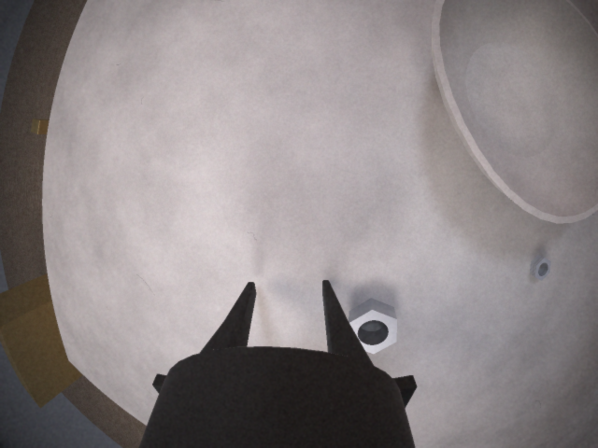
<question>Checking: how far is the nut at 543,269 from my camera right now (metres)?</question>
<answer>0.108</answer>
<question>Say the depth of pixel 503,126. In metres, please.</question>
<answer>0.1</answer>
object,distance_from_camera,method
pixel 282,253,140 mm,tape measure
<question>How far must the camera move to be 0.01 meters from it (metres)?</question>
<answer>0.13</answer>
